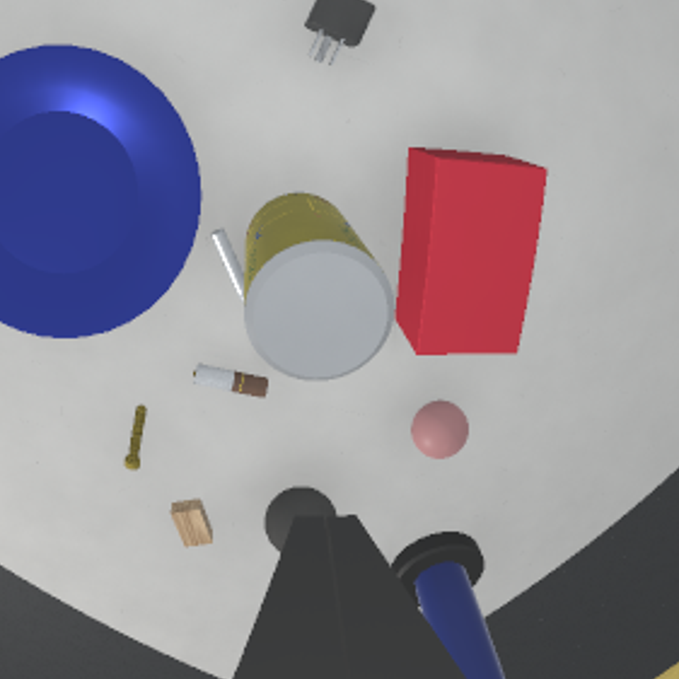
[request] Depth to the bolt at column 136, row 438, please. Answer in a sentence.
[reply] In camera coordinates, the bolt at column 136, row 438 has a depth of 37.7 cm.
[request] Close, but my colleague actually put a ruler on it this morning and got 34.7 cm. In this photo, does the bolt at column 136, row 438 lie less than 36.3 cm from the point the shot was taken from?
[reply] yes
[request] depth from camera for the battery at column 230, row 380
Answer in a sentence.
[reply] The depth at the battery at column 230, row 380 is 33.4 cm.
